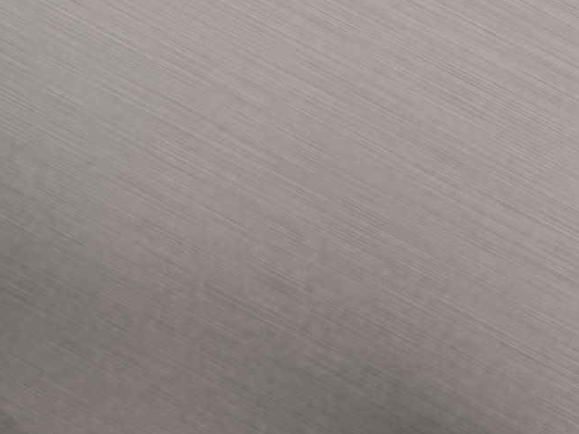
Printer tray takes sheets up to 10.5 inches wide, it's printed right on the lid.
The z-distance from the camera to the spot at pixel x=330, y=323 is 24 inches.
